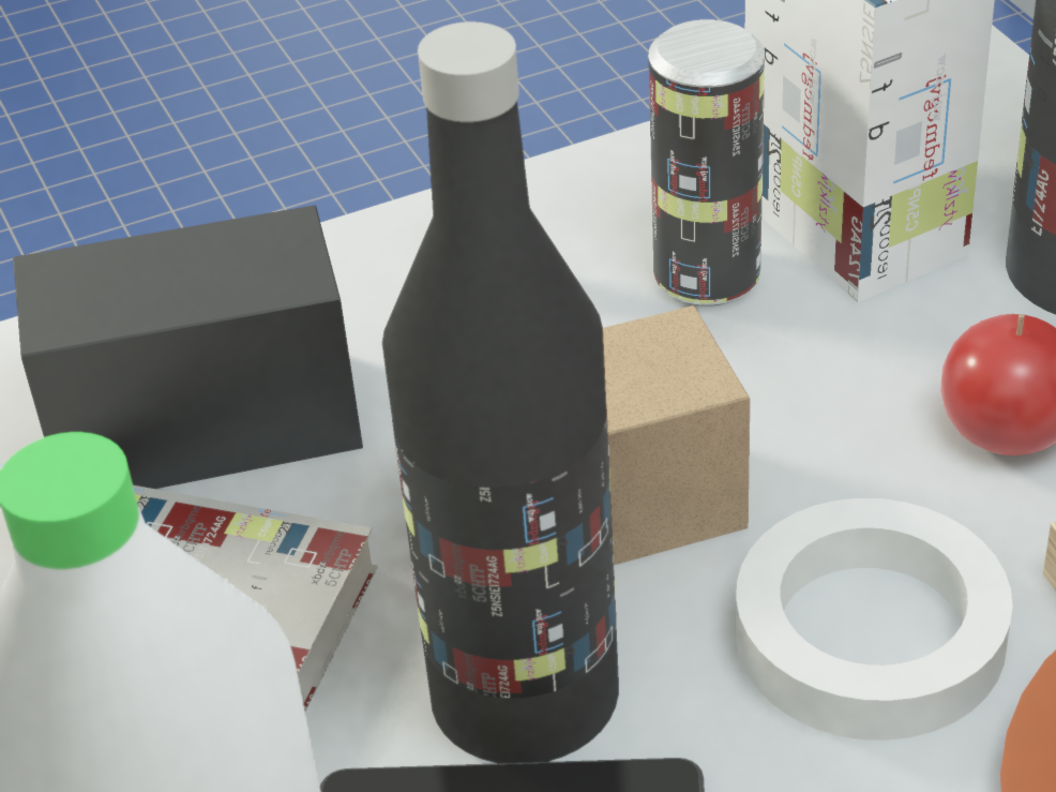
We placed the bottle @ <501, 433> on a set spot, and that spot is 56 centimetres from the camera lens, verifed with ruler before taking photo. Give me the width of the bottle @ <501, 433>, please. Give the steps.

Distance = 56.0 cm (from the question)
Opposite edges: (389, 397), (605, 387)
Apparent size = √((605 - 389)² + (397 - 387)²) = 216 px
Focal length ≈ 2100 px
Actual size = distance × apparent size / focal length = 56.0 × 216 / 2100 = 5.8 cm
